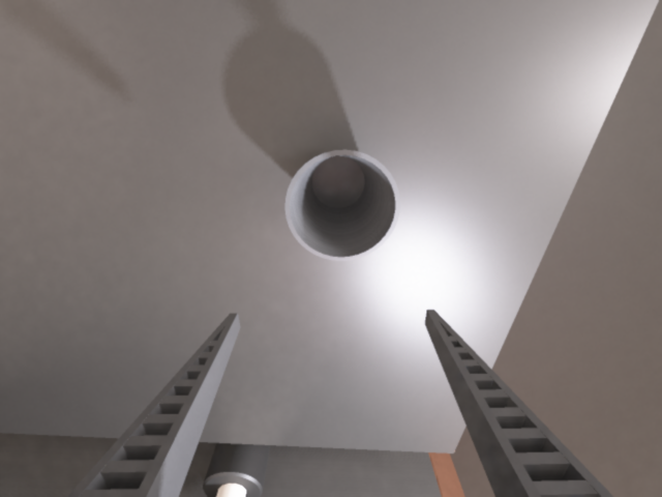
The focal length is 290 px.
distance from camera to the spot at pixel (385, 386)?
Approximately 381 millimeters.

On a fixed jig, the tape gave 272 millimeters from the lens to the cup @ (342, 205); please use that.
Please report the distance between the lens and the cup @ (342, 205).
272 millimeters.

